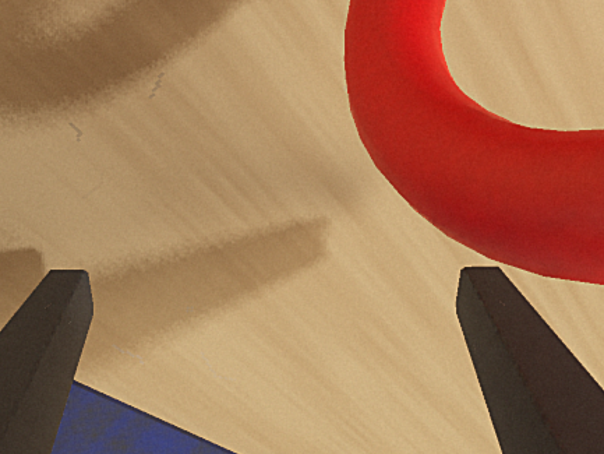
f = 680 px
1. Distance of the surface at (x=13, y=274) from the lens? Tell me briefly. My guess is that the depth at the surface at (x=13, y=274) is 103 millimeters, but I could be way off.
Around 106 millimeters.
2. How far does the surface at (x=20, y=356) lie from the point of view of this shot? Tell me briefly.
Close to 78 millimeters.
